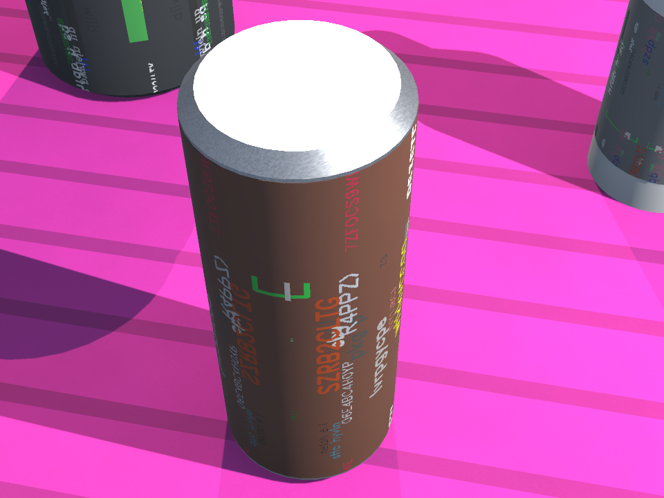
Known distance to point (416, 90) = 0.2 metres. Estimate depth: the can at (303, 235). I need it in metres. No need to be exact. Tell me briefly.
It's 0.19 metres away.
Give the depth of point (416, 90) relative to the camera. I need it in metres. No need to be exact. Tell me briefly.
That's 0.2 metres.
